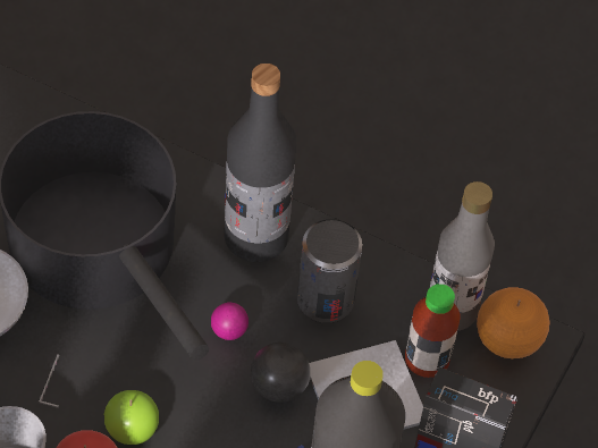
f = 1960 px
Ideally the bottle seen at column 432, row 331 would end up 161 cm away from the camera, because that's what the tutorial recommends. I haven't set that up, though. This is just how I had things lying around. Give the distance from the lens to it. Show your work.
Physical span ≈ 4.9 cm
Edge pixels: (411, 325), (455, 335)
Span in pixels = √((455 − 411)² + (335 − 325)²) = 45 px
Distance from the camera = focal length × physical span ÷ span in pixels = 1960 × 4.9 ÷ 45 = 213.4 cm
